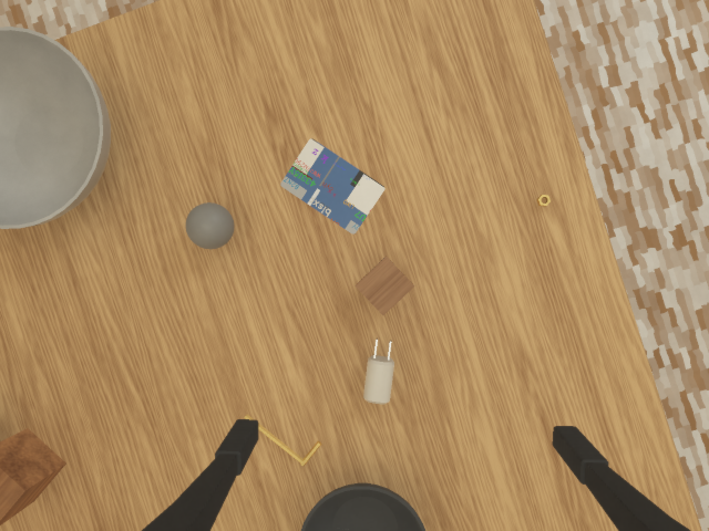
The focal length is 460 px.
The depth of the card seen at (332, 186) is 0.435 m.
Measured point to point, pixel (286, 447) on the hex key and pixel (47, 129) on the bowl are 0.387 m apart.
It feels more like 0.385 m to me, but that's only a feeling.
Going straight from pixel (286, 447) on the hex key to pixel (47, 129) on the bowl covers 0.387 m.
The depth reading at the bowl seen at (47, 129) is 0.448 m.
